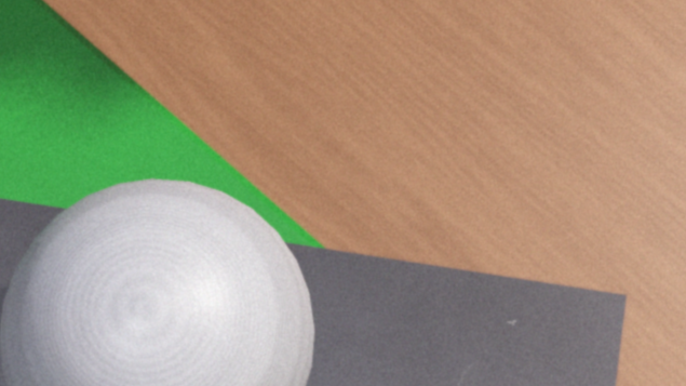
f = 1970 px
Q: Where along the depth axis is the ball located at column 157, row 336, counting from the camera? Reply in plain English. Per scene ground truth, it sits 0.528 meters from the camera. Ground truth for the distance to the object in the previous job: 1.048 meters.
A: 0.528 meters, as you mentioned.
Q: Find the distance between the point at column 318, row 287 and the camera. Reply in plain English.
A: Depth: 0.623 meters.
